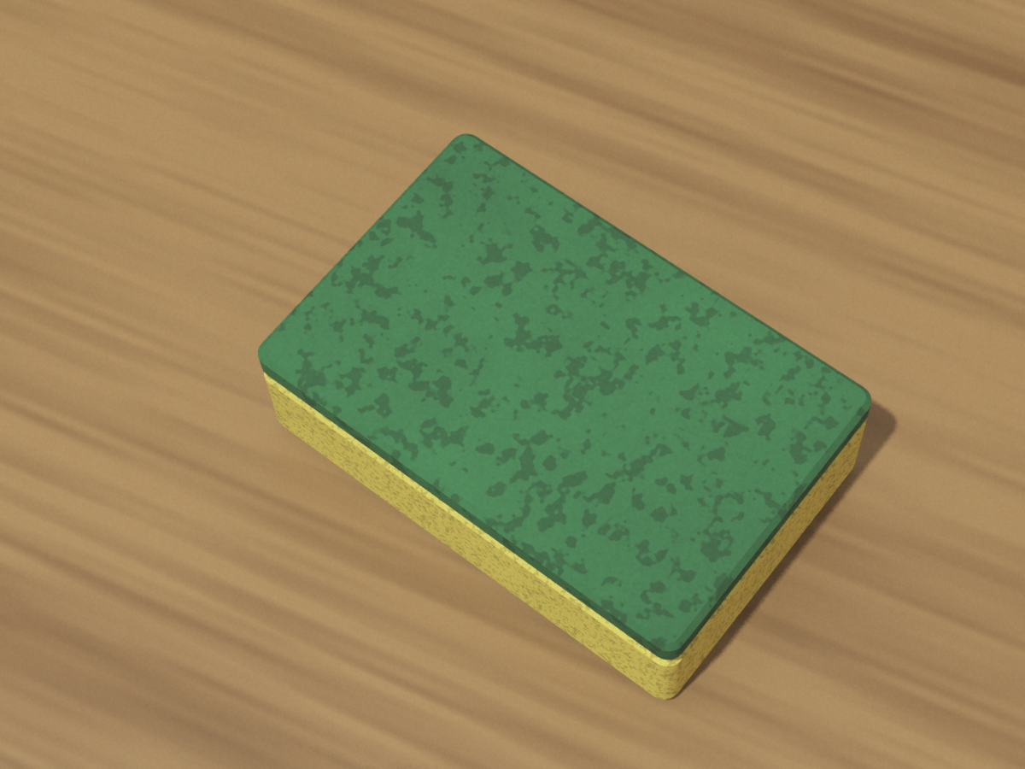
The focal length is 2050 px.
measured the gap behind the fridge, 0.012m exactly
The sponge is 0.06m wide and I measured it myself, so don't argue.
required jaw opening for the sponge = 0.06m
